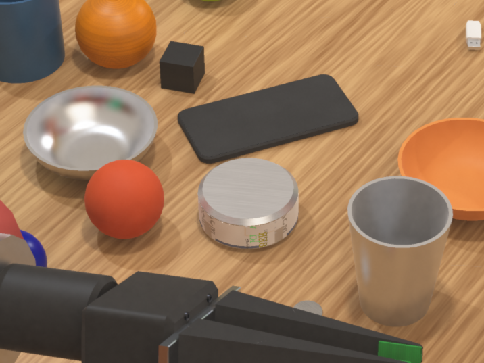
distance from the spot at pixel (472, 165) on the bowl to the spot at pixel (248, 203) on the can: 0.22 m
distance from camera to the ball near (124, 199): 1.27 m
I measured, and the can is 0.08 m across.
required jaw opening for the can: 0.08 m
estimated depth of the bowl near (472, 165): 1.33 m
